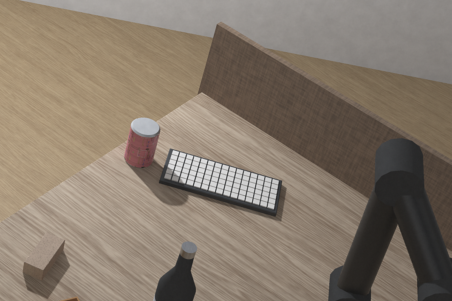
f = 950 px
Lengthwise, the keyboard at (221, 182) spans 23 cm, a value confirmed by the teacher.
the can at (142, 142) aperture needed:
6 cm
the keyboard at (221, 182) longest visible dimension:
23 cm
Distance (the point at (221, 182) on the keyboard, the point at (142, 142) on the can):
17 cm
